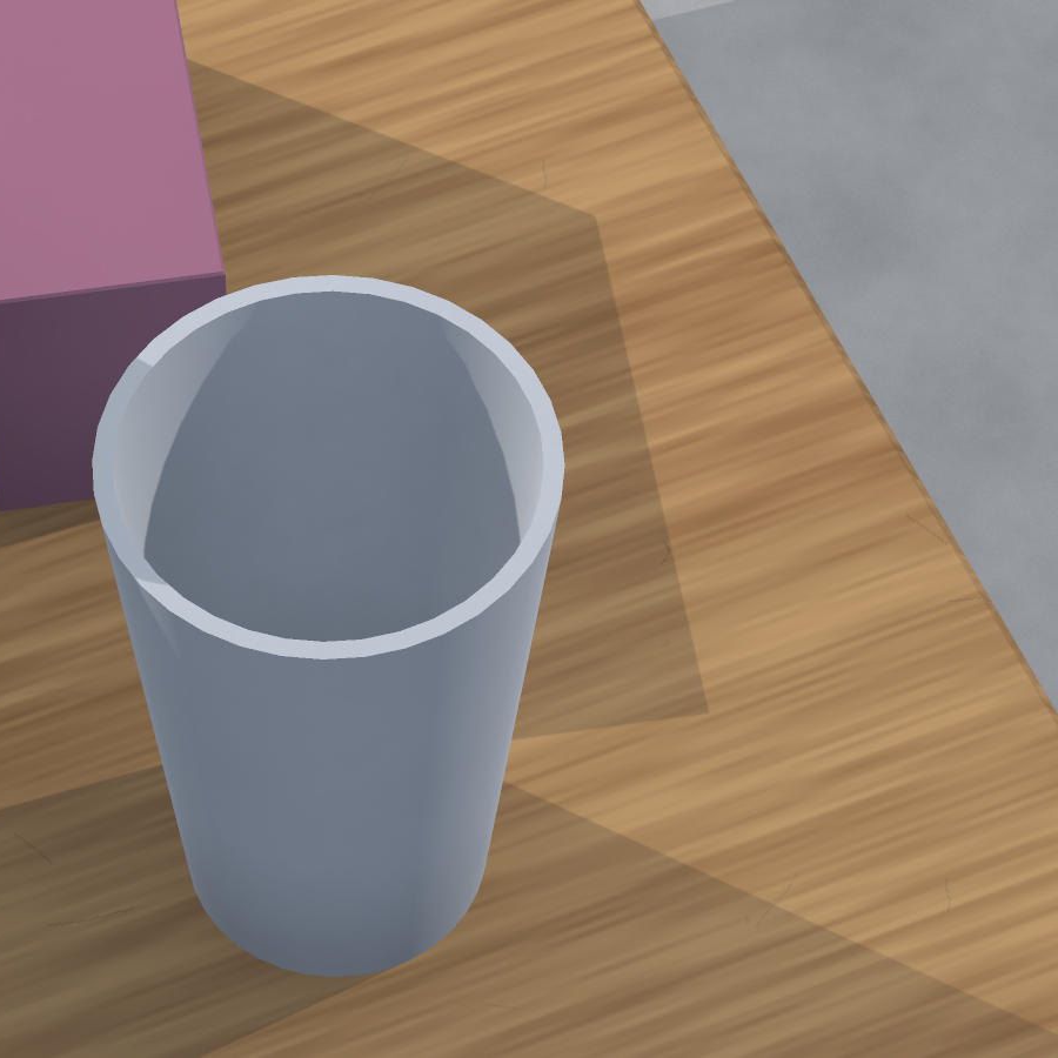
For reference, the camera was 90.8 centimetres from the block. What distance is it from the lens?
90.8 centimetres
